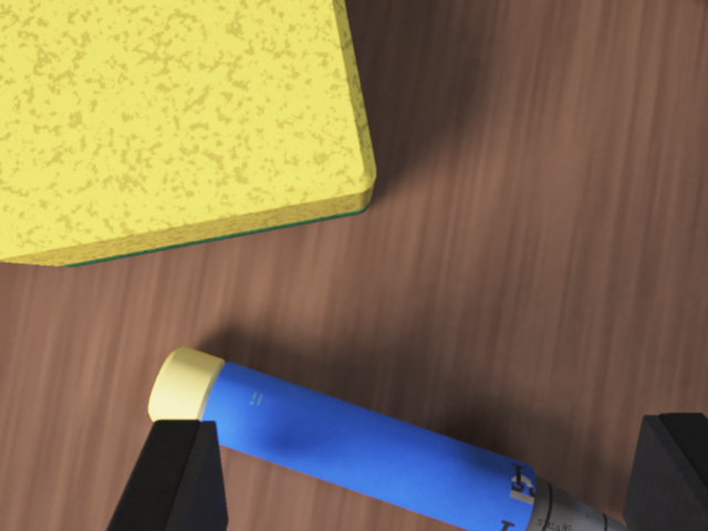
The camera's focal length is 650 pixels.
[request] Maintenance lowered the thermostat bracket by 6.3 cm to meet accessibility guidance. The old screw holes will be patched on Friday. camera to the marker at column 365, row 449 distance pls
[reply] 11.3 cm.
